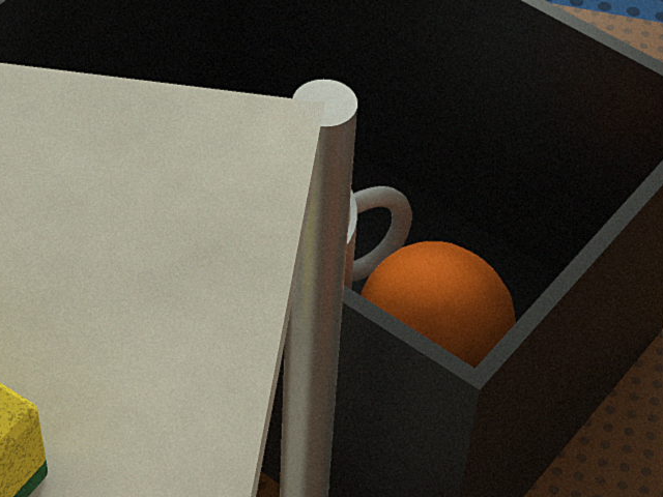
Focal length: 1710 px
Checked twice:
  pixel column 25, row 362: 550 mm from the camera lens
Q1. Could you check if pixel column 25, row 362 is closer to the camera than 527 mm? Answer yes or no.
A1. no

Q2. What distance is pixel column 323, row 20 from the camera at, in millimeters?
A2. 1028

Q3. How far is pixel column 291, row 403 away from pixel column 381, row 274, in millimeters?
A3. 162

